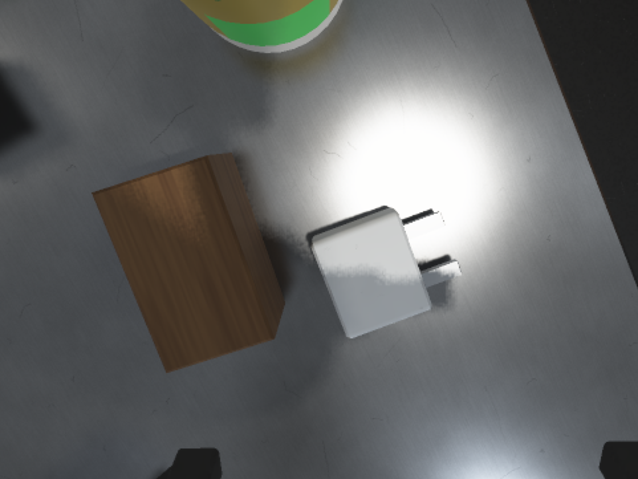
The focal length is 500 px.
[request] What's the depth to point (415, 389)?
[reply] 231 mm
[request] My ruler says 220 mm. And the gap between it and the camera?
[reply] 220 mm
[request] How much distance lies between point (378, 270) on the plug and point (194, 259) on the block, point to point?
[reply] 68 mm
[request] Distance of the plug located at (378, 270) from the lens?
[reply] 193 mm
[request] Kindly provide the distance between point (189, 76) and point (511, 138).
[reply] 129 mm
